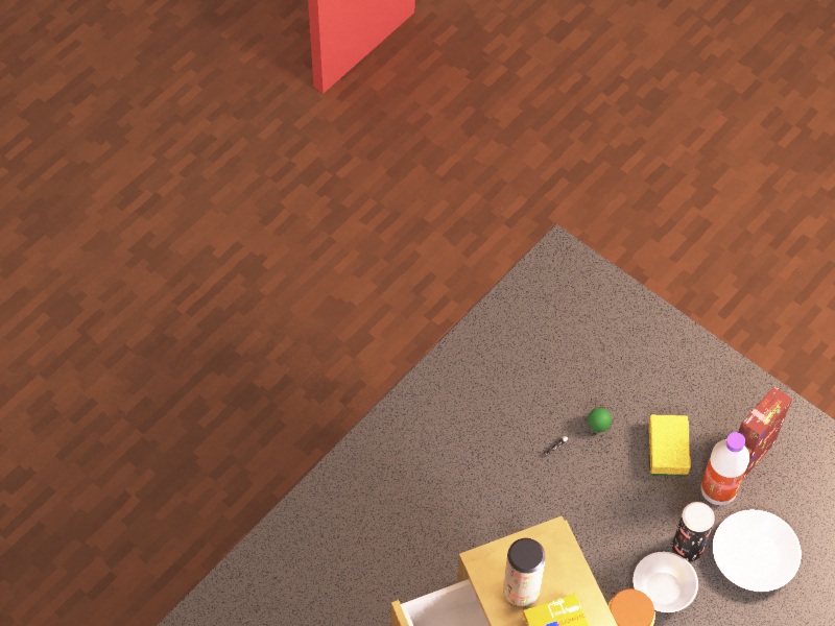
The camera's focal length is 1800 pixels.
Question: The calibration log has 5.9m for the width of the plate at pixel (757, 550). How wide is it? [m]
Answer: Roughly 0.15m. The 5.9m figure must have the wrong number or unit.

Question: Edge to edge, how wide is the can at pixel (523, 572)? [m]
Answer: 0.05m

